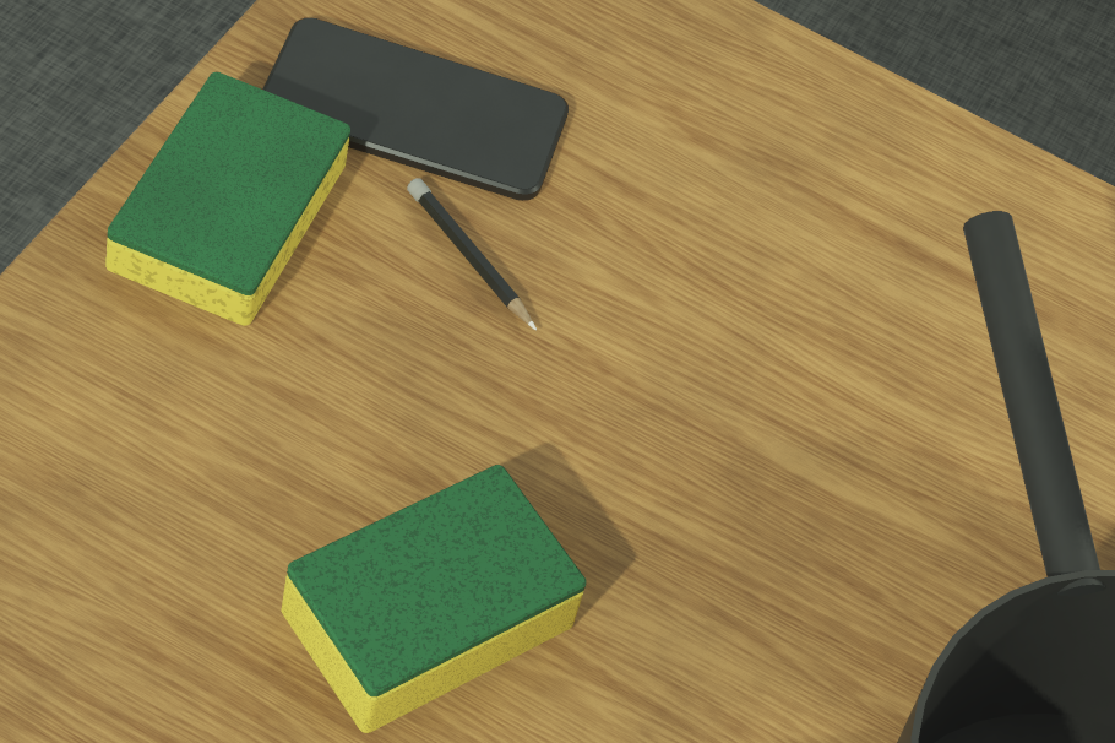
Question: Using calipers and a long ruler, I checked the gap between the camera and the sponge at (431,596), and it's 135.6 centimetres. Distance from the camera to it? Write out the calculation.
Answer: Distance = 135.6 cm, as given
Answer: 135.6 cm
